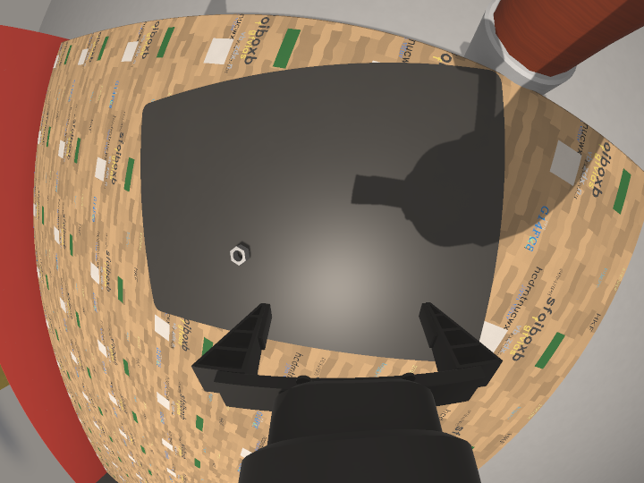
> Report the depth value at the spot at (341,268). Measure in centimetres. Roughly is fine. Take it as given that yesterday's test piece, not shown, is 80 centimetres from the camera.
24
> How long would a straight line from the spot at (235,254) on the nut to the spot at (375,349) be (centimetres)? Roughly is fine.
16
